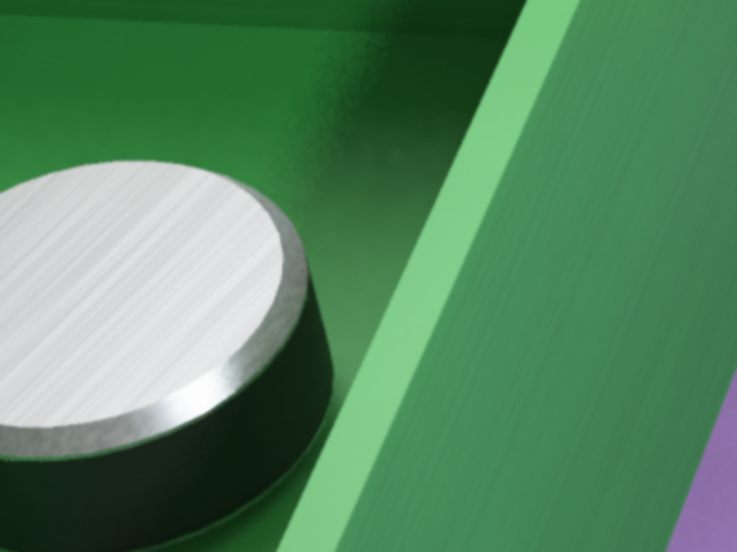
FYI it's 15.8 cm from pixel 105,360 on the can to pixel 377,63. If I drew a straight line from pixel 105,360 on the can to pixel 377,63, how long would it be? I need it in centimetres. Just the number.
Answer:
15.8
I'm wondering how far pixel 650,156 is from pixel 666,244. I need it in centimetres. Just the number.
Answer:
2.4
